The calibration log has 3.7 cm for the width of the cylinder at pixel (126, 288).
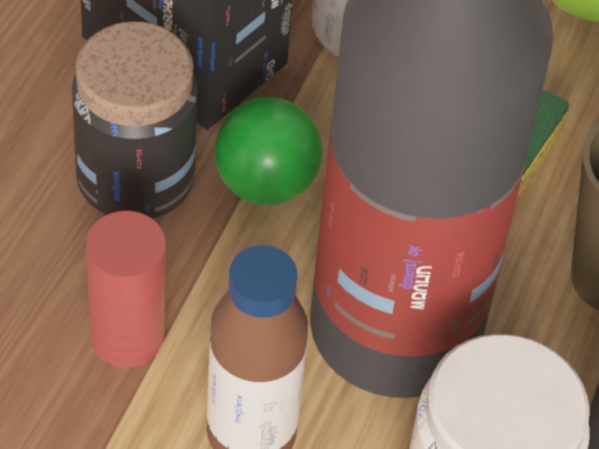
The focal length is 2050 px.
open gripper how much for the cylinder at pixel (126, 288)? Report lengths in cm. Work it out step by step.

True size = 3.7 cm (from the question)
So the width is 3.7 cm.
